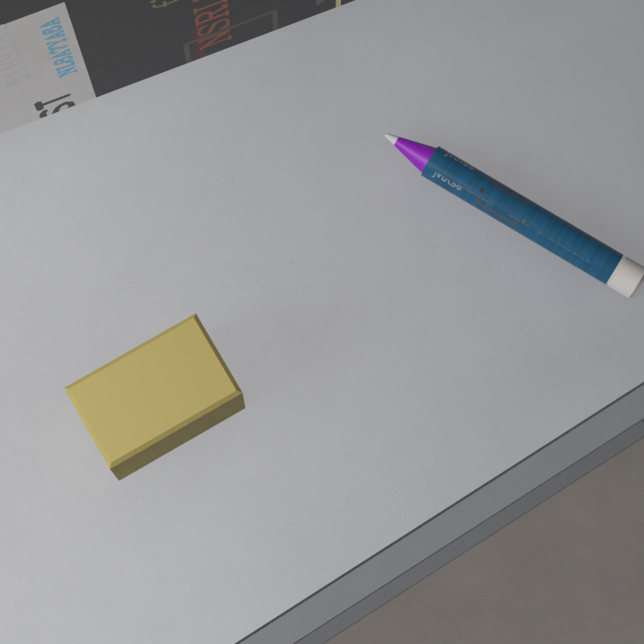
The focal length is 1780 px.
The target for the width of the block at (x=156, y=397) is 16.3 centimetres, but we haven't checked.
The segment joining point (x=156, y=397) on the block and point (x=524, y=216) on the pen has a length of 12.8 centimetres.
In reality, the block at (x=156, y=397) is 4.4 centimetres wide.
